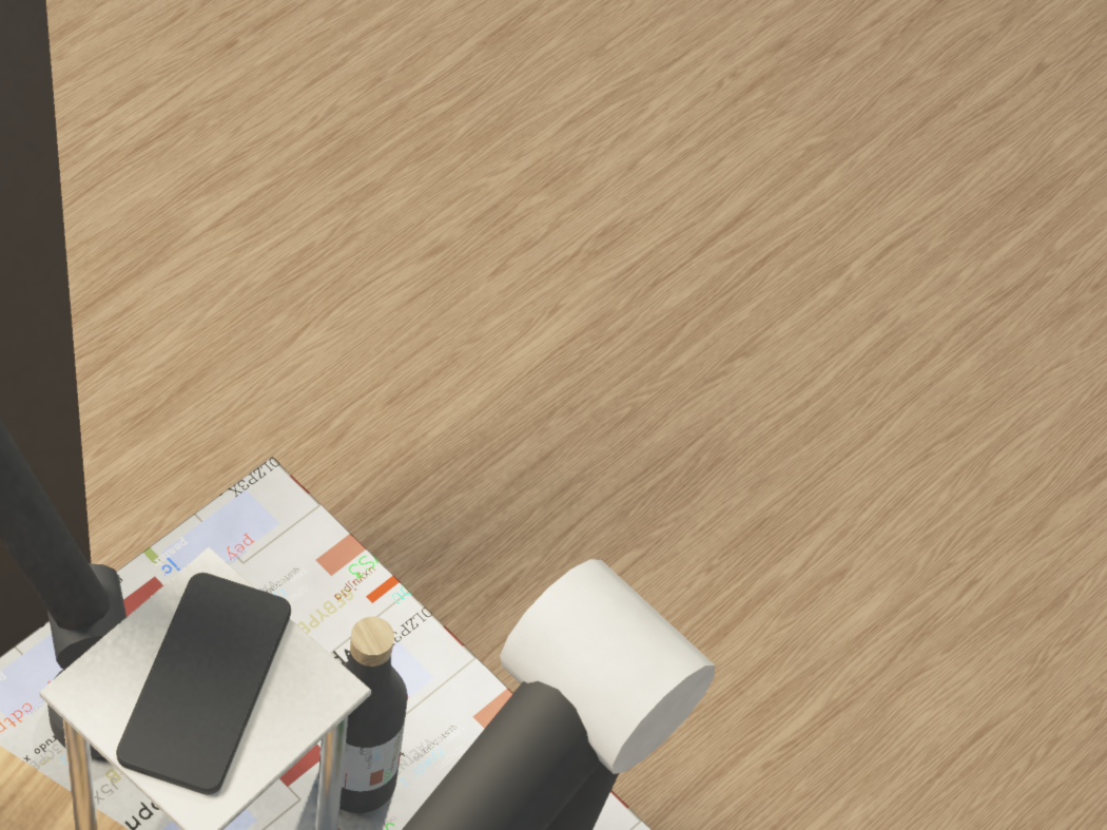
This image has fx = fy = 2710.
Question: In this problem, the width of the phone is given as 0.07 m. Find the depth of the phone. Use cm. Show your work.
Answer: Physical size = 7.0 cm (your figure)
Endpoints: (153, 662), (254, 703)
Size in the image = √((254 − 153)² + (703 − 662)²) = 109 px
Distance = focal length × physical size ÷ size in the image = 2710 × 7.0 ÷ 109 = 174.0 cm
